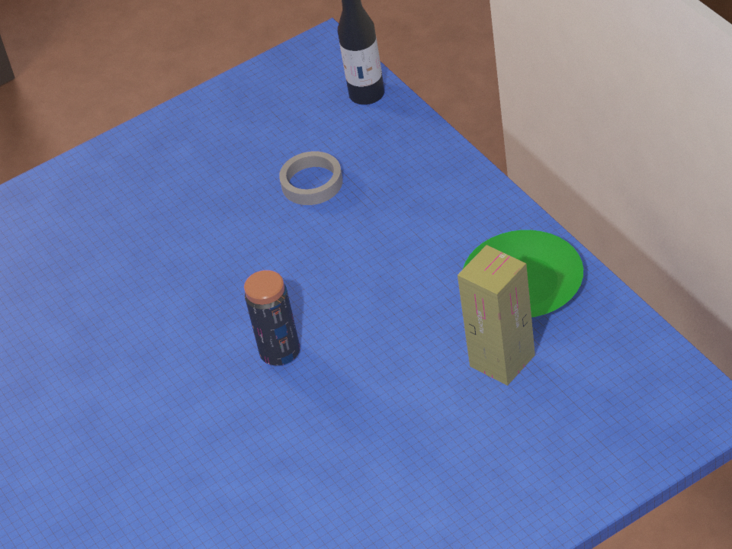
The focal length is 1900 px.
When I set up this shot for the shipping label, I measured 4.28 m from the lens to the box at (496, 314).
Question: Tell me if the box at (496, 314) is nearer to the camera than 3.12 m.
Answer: Nope.

